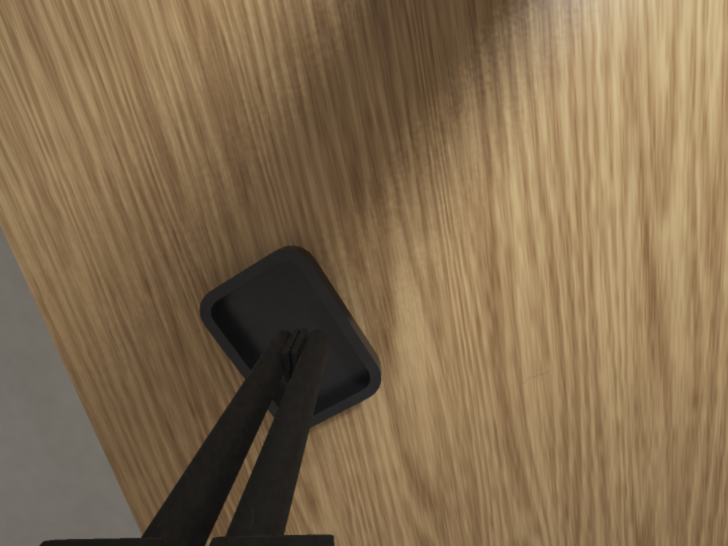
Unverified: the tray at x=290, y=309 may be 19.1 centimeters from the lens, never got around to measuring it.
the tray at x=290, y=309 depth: 22.2 centimeters.
